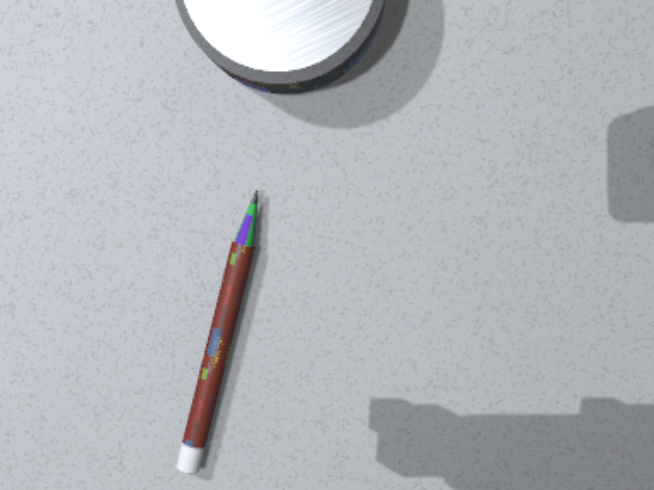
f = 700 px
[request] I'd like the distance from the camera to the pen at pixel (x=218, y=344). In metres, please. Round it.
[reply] 0.31 metres.
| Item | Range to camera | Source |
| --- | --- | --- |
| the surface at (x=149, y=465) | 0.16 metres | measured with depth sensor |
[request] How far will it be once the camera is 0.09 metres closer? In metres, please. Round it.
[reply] 0.07 metres.
